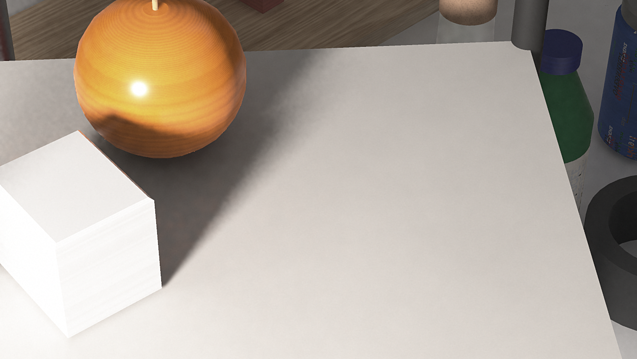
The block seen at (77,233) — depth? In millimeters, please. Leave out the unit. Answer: 538
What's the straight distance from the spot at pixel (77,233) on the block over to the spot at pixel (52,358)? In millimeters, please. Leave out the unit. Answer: 52
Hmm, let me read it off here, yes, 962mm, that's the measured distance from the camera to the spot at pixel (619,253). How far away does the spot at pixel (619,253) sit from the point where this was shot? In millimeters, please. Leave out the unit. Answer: 962
